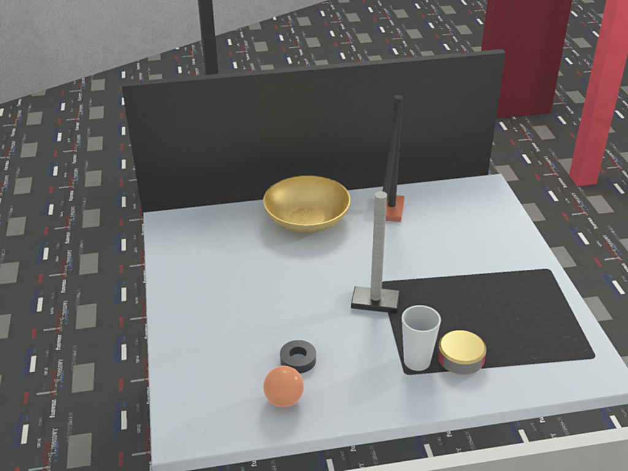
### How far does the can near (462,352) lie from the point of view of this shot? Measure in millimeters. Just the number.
1500

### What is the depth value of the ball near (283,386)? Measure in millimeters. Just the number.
1404

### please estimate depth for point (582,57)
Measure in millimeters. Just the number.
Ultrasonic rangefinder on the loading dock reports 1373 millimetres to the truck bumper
3890

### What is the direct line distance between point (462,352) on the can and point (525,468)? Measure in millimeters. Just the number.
378

